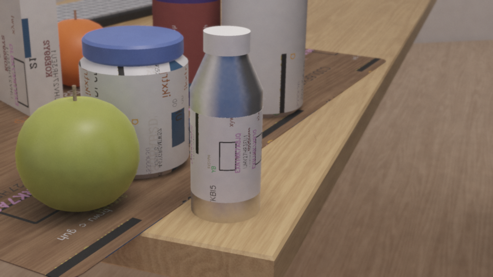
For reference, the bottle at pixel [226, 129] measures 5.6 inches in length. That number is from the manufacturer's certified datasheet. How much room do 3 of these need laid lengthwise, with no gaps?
16.8 inches
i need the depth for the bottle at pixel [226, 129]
19.3 inches
